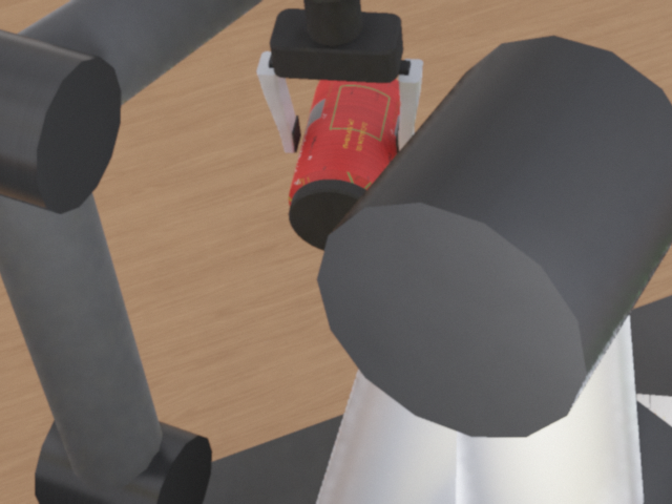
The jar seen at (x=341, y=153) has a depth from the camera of 1.448 m.
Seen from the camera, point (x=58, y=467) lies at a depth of 1.218 m.
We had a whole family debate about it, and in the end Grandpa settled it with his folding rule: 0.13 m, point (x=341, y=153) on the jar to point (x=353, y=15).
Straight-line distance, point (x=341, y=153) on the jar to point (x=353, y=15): 0.13 m.
